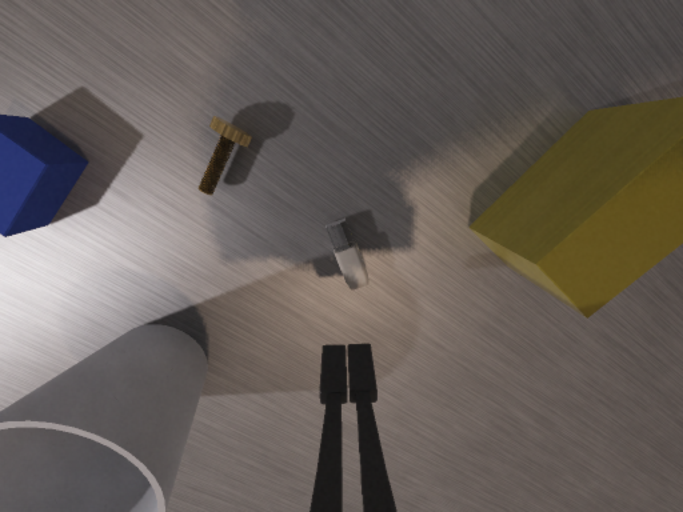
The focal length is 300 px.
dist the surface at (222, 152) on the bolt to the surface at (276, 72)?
0.048 meters.
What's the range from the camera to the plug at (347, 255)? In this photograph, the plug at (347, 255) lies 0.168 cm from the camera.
It looks closer to 0.168 meters, so I'd double-check that 0.168 cm.
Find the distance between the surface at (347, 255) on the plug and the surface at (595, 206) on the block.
0.11 meters.
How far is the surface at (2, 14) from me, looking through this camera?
0.135 meters.
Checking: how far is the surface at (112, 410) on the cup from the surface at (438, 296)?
0.176 meters.
